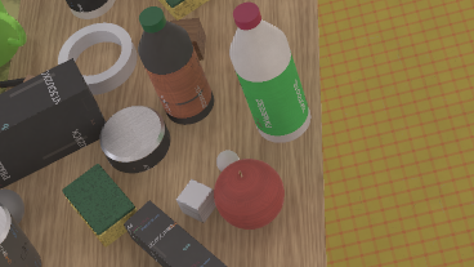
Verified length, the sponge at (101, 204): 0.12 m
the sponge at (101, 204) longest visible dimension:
0.12 m
